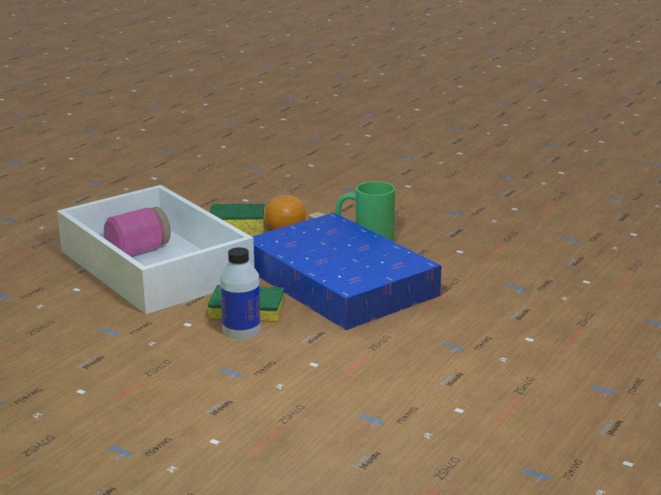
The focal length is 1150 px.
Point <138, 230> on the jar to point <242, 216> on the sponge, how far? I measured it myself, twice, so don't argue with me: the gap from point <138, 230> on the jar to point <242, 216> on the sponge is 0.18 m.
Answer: The answer is 0.18 m.
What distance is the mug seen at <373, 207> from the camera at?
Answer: The camera is 1.8 m from the mug seen at <373, 207>.
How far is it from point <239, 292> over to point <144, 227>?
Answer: Straight line: 0.32 m.
